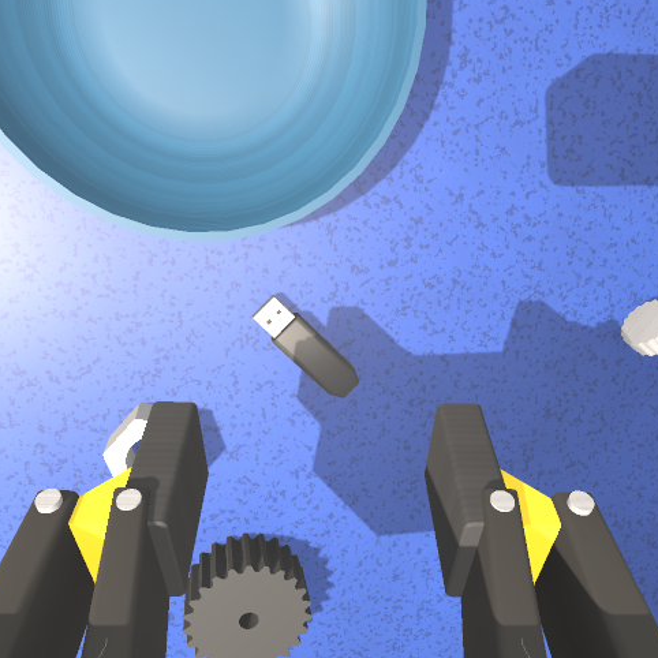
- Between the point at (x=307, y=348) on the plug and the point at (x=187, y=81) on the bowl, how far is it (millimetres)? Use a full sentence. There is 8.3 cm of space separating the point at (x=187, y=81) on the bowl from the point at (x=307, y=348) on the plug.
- The straight-line distance between the point at (x=187, y=81) on the bowl and the point at (x=307, y=348) on the plug is 83 mm.
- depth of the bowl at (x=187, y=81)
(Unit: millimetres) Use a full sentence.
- The bowl at (x=187, y=81) is at a depth of 156 mm.
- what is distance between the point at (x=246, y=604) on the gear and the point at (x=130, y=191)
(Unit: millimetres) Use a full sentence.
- The Euclidean distance from the point at (x=246, y=604) on the gear to the point at (x=130, y=191) measures 133 mm.
